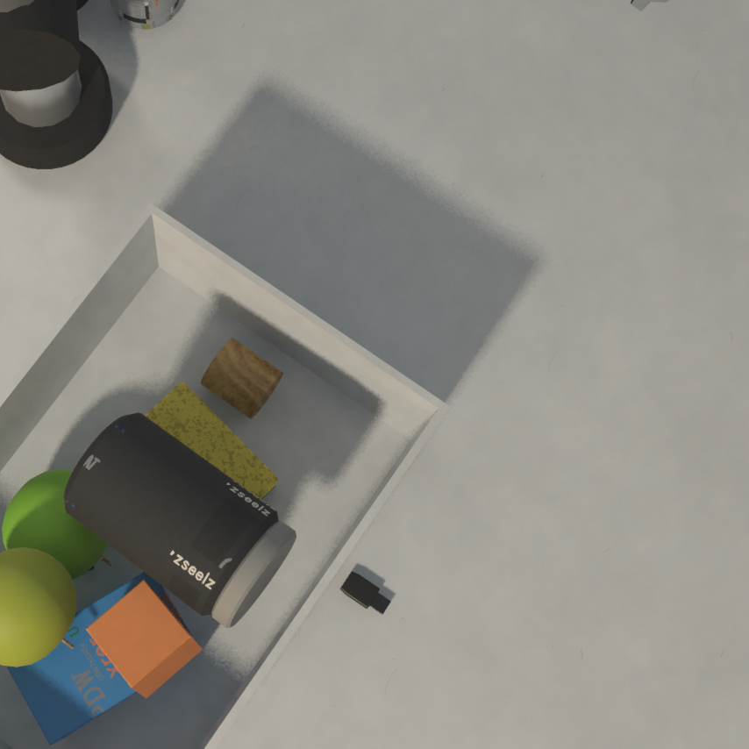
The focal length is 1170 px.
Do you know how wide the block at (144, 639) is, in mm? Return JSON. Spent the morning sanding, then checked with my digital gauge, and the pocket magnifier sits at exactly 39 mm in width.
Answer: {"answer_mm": 50}
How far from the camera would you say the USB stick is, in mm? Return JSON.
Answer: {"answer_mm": 897}
